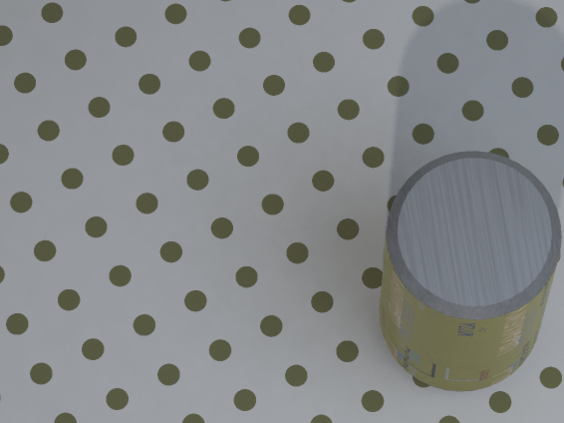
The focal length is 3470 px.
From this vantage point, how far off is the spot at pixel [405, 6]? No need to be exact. 1.5 m
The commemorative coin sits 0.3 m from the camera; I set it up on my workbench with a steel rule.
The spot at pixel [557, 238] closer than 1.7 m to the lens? yes
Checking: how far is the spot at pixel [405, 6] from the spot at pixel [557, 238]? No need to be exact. 0.2 m
